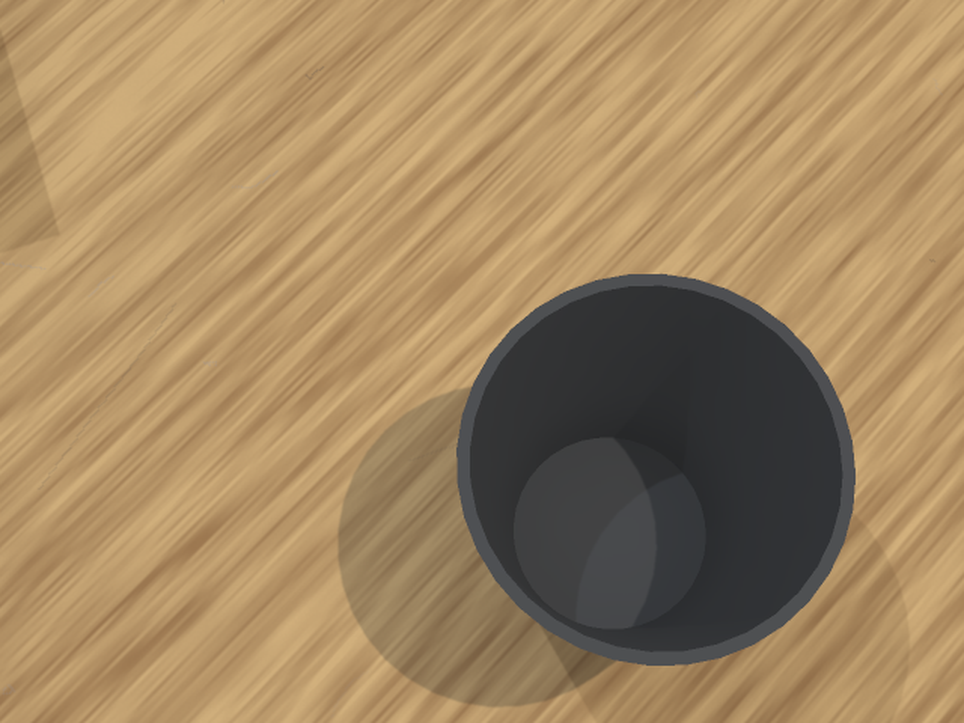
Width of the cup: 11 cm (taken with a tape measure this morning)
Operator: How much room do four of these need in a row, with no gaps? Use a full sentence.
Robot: That would be 44 cm.
